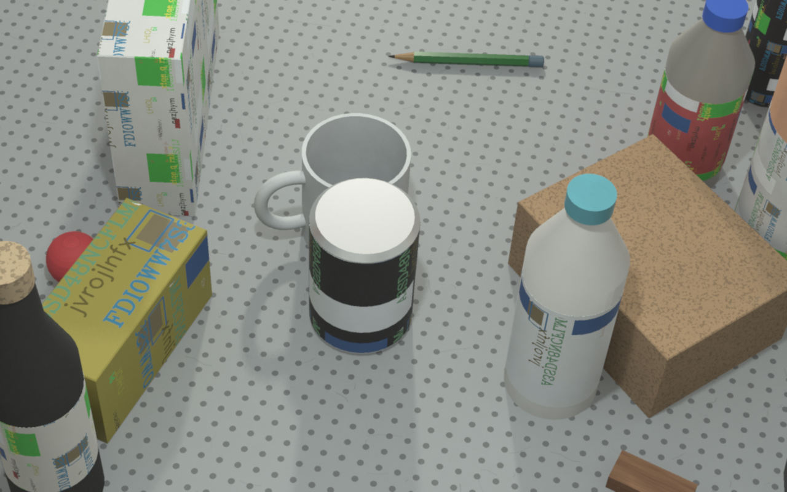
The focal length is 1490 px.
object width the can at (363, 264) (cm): 7.2
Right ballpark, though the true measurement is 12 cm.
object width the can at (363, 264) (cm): 12
